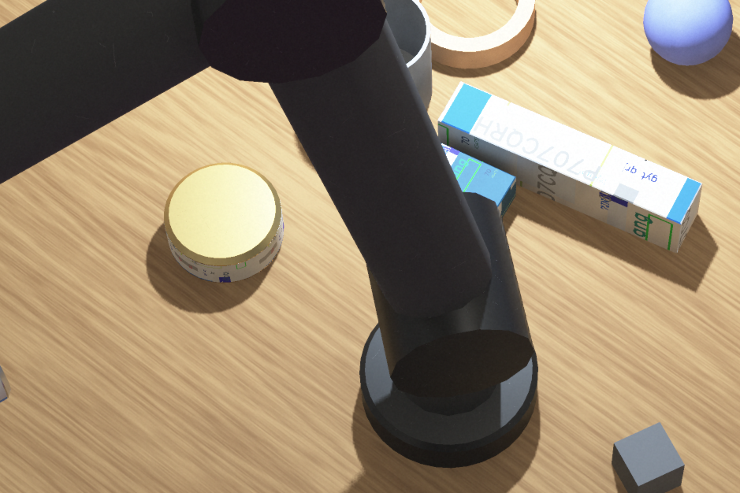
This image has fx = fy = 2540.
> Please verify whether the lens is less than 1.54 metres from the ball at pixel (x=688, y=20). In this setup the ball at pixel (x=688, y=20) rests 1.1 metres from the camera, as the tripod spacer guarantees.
Yes.
